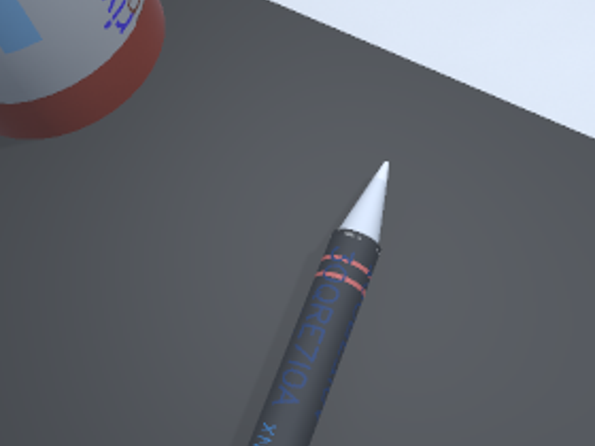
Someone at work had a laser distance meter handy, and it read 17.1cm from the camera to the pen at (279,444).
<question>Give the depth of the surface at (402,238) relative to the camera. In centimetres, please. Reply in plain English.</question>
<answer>The depth is 19.9cm.</answer>
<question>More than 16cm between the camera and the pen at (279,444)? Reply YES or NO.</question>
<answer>YES</answer>
